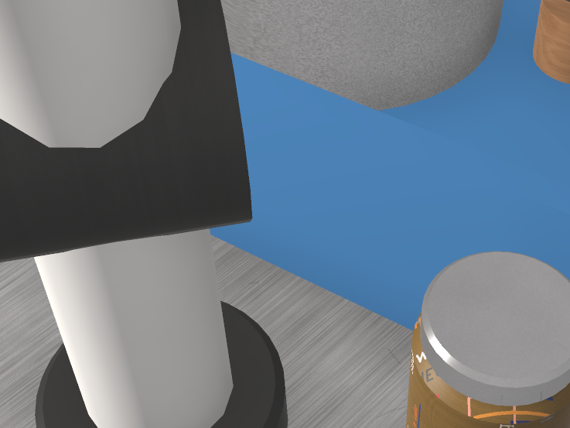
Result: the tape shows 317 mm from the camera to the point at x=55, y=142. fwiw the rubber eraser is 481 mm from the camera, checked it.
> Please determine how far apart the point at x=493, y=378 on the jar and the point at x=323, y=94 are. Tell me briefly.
I get 171 mm.
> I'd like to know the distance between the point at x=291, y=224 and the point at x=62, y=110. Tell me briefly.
248 mm
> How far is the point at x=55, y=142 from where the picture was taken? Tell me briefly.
It's 317 mm away.
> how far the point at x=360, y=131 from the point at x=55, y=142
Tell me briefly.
Straight line: 176 mm.
